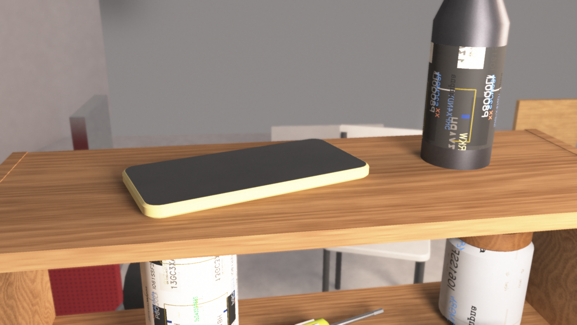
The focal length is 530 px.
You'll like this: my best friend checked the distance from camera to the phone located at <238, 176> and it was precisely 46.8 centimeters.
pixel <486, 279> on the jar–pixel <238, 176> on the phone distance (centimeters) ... 29.5
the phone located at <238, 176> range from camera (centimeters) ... 46.8
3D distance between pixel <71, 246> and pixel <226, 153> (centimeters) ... 19.2
